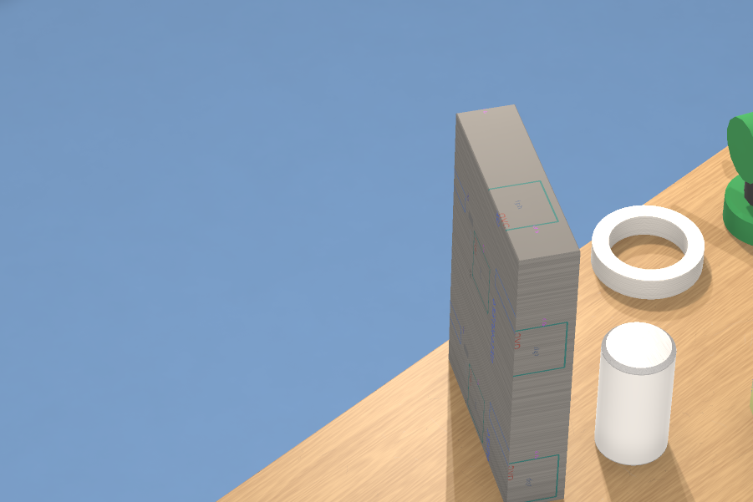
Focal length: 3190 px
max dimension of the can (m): 0.13
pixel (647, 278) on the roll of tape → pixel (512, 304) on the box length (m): 0.37
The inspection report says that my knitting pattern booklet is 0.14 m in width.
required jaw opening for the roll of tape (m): 0.11
